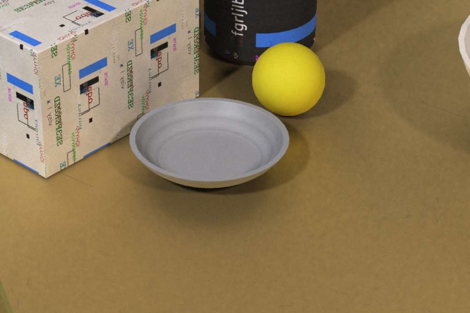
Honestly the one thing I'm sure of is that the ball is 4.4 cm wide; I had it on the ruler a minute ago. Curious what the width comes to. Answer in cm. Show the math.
Real size ≈ 4.4 cm (as stated)
There's nothing to calculate: the width is 4.4 cm.
